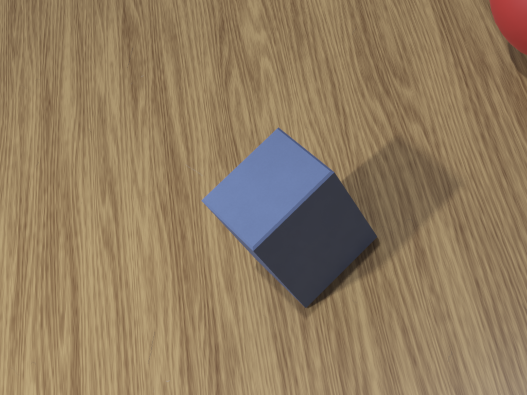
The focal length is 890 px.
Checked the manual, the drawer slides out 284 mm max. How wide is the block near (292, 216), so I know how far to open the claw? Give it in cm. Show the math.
Distance ≈ 45.3 cm
Edge pixels: (252, 255), (334, 173)
Size in the image = √((334 − 252)² + (255 − 173)²) = 116 px
Actual size = distance × size in the image ÷ focal length = 45.3 × 116 ÷ 890 = 5.9 cm
